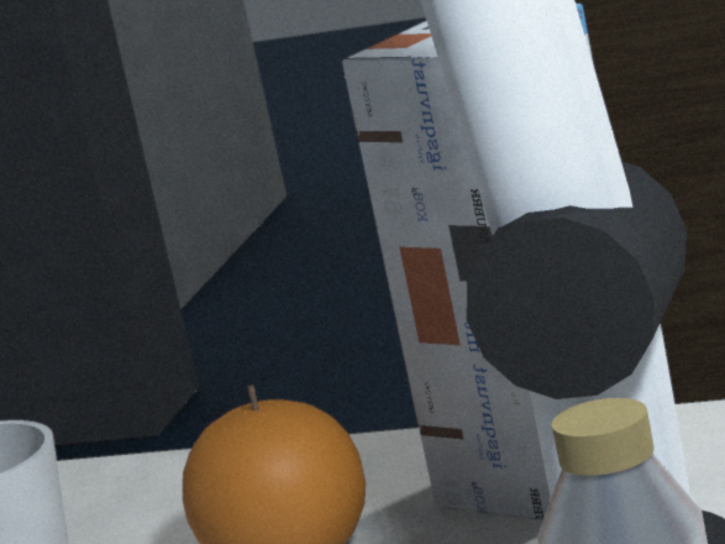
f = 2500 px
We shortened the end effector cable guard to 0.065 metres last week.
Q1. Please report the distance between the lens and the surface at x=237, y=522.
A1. I'd estimate 0.976 metres.

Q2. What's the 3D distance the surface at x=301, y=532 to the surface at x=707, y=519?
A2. roughly 0.17 metres

